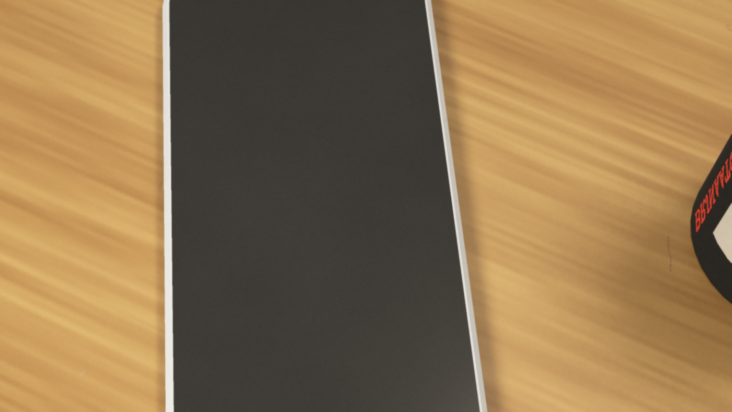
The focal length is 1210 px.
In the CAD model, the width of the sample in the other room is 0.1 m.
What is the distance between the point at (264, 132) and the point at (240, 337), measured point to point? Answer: 0.059 m.
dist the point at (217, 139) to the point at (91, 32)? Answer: 0.057 m.
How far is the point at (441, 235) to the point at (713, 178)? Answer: 0.069 m.
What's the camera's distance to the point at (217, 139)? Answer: 0.322 m.
